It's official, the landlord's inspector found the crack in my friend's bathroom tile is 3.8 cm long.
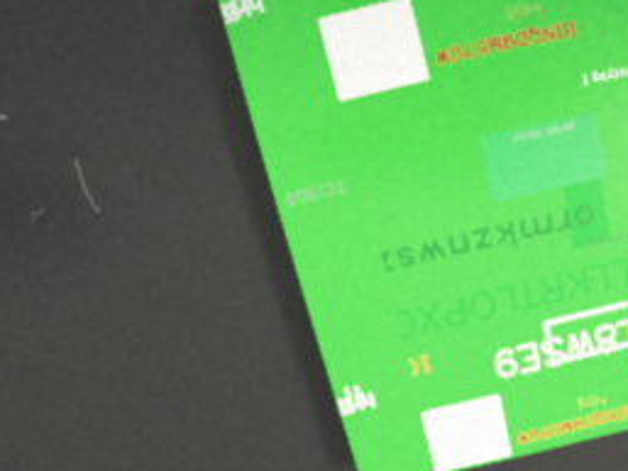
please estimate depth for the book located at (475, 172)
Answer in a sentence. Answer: Along the camera's viewing axis, the book located at (475, 172) is 22.6 cm out.
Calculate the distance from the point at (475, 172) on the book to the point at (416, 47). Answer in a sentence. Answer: The point at (475, 172) on the book and the point at (416, 47) are 4 cm apart.
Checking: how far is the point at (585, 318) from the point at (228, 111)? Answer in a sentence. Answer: A straight line from the point at (585, 318) to the point at (228, 111) would be 12.8 cm long.
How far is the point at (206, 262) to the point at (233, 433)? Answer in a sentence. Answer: From the point at (206, 262) to the point at (233, 433) it is 6.4 cm.
